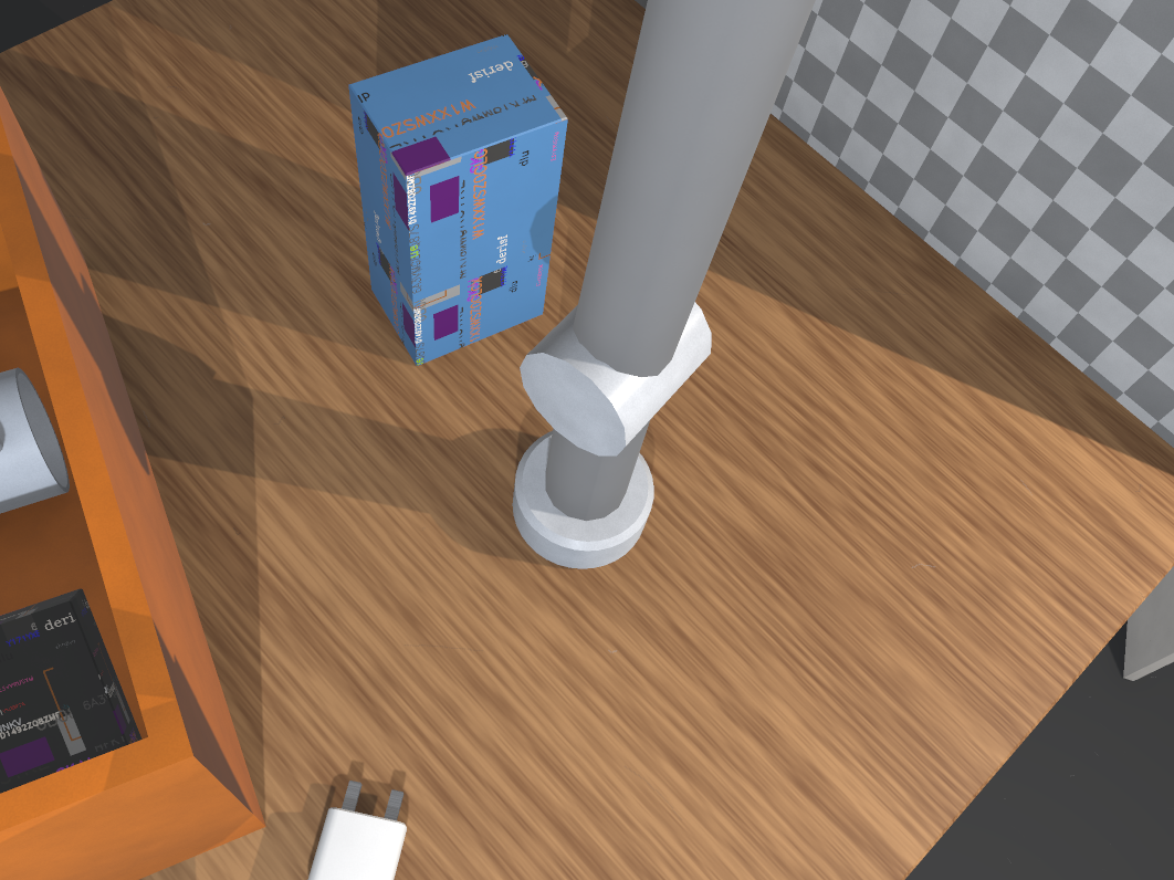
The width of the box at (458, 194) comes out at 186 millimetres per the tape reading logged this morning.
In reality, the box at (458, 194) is 186 millimetres wide.
